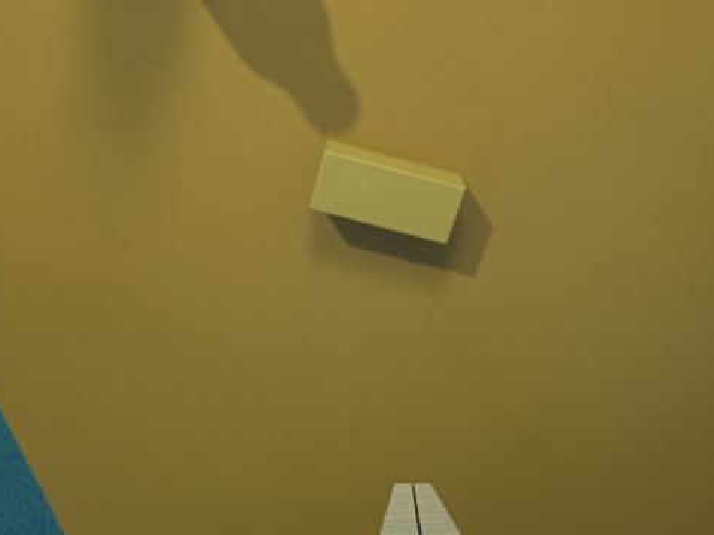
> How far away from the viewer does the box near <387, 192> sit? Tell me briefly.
Measured from the camera, the box near <387, 192> is 39.7 cm away.
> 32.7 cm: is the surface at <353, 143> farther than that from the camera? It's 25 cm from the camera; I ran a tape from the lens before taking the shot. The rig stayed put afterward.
no
